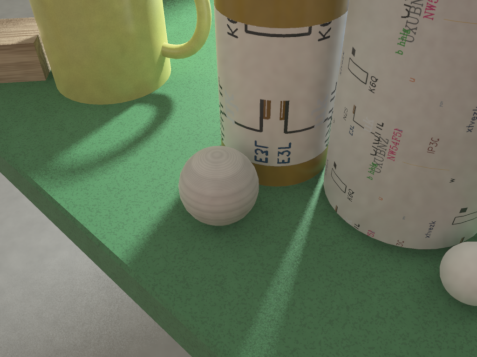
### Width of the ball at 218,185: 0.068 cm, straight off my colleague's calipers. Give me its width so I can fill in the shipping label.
About 3.8 cm, going by the photo. Is 0.068 cm a typo?

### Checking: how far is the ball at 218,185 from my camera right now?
20.8 cm, roughly.

